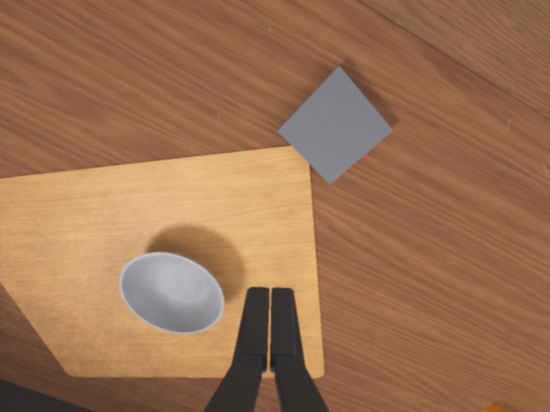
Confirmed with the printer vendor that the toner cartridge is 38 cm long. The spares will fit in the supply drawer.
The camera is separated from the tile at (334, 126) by 19 cm.
